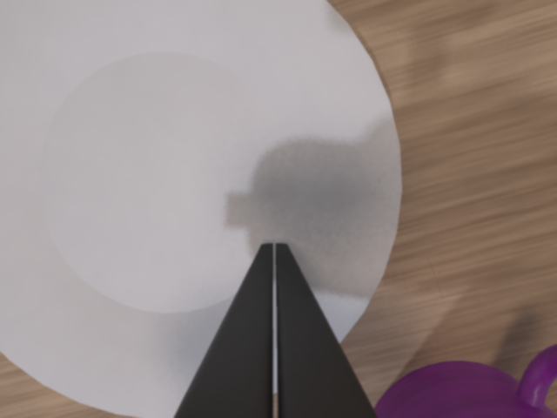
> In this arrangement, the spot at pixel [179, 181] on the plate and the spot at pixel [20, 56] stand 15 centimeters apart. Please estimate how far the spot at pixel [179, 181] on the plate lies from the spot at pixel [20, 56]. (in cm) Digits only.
15
